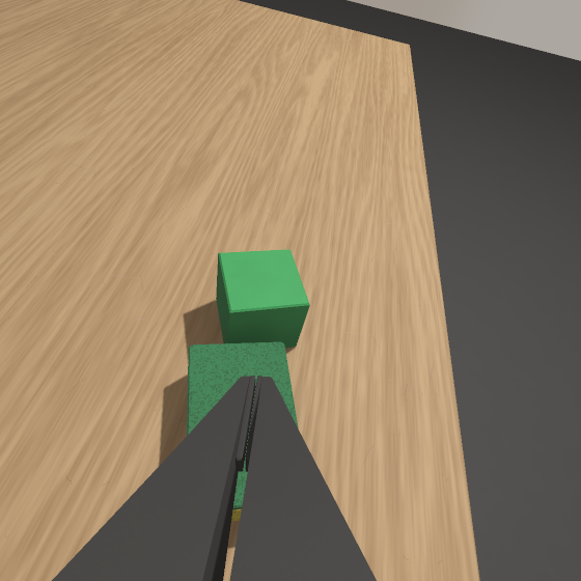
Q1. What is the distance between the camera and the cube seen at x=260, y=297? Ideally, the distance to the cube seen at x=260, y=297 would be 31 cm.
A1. 27 cm

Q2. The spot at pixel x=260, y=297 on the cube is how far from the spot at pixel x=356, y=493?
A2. 14 cm

